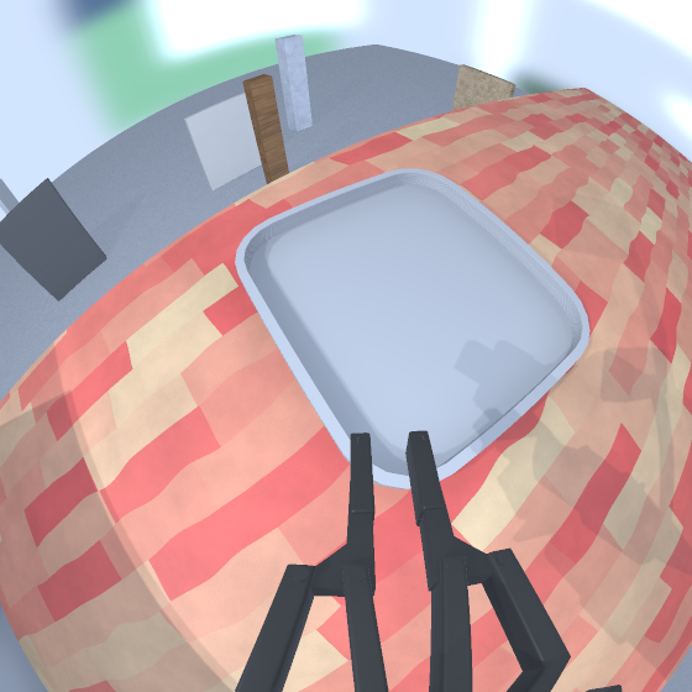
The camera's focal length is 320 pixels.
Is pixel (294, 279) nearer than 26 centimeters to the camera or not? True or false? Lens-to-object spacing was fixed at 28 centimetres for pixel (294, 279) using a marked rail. false
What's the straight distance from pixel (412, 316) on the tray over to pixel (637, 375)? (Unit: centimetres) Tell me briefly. It comes to 24.4 centimeters.
